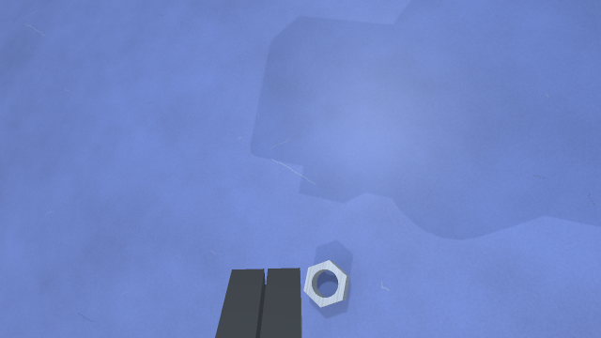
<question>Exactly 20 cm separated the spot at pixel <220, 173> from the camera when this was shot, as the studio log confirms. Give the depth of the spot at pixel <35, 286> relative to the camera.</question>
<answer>21.2 cm.</answer>
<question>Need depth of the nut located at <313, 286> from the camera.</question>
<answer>16.3 cm.</answer>
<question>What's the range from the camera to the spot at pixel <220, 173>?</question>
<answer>20 cm.</answer>
